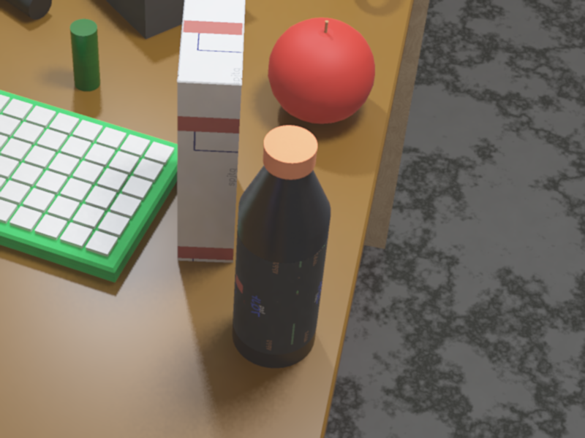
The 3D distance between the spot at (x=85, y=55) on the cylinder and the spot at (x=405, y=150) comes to 1.237 m.
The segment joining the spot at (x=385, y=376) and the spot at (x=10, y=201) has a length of 1.029 m.
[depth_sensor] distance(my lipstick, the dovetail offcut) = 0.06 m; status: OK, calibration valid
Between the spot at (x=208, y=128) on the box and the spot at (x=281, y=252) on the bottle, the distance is 0.1 m.
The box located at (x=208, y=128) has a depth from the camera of 0.792 m.
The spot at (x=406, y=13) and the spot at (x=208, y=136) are 0.347 m apart.
